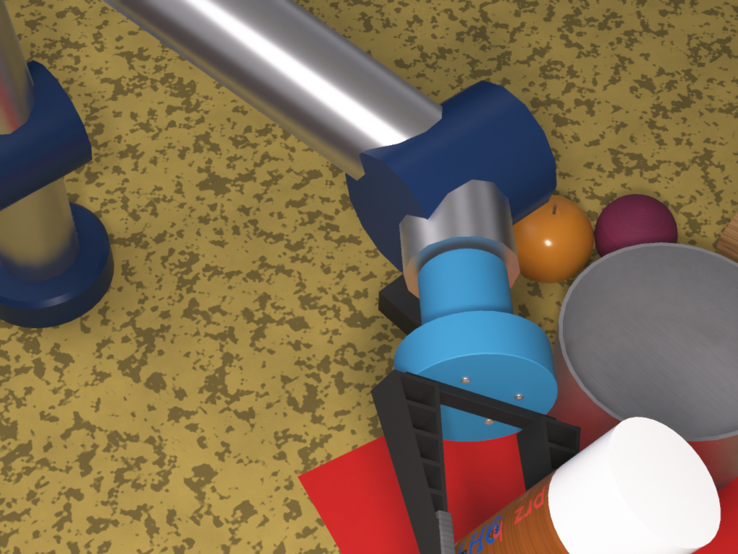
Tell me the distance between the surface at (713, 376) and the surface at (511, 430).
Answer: roughly 37.5 cm
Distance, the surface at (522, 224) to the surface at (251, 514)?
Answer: roughly 31 cm
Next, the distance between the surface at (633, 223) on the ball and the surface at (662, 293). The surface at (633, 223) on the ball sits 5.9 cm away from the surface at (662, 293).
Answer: 5.9 cm
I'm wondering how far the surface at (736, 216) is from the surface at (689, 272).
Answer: roughly 6.9 cm
